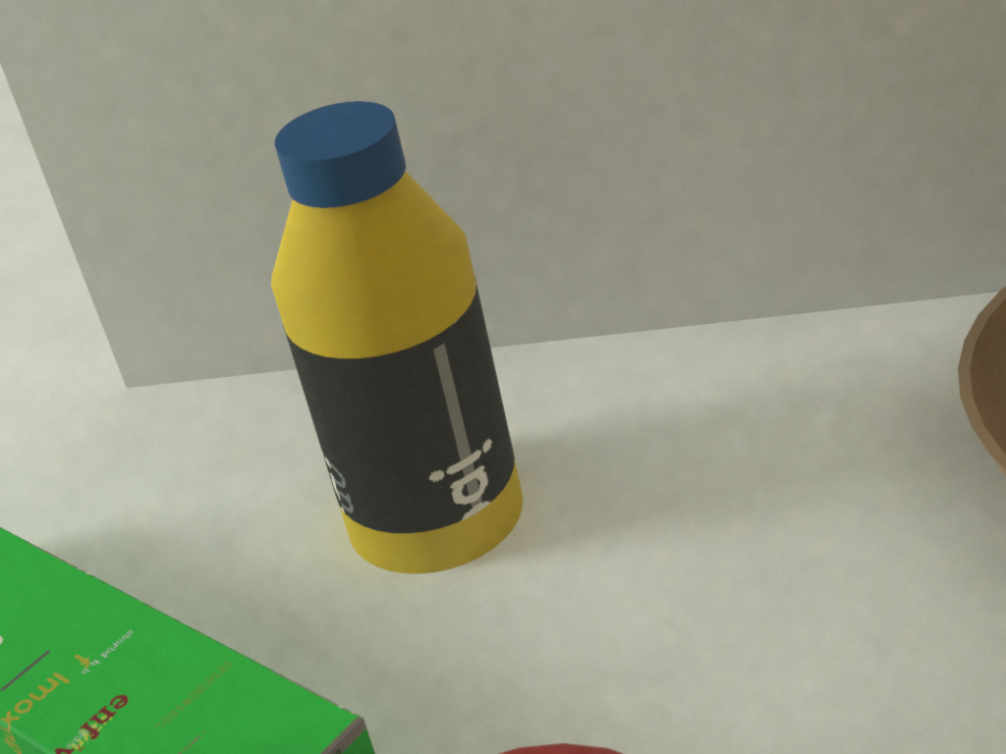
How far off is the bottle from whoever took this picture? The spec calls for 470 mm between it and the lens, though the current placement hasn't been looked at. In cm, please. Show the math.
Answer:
Actual size ≈ 5.0 cm
Opposite edges: (294, 358), (482, 315)
Size in pixels = sqrt((482 - 294)^2 + (358 - 315)^2) = 193 px
Focal length ≈ 1590 px
Distance = focal length * actual size / size in pixels = 1590 * 5.0 / 193 = 41.2 cm
